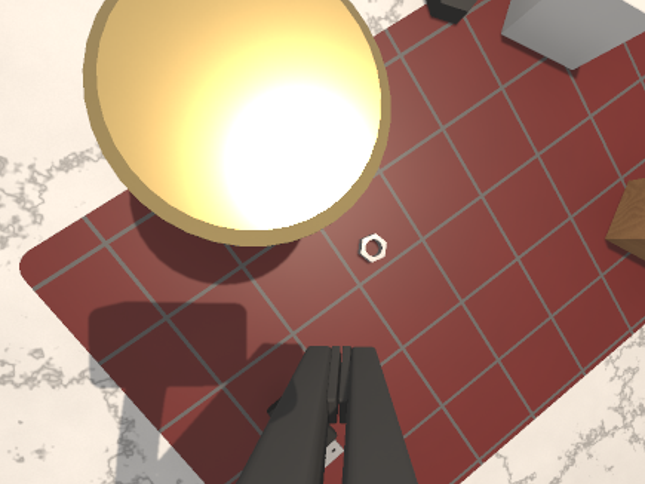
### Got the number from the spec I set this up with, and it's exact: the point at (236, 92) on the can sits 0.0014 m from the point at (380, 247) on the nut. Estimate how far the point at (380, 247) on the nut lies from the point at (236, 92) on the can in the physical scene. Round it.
0.0014 m can't be right. It looks like about 0.13 m.

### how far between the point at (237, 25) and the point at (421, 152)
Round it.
0.14 m.

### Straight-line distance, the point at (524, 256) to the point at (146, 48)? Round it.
0.21 m.

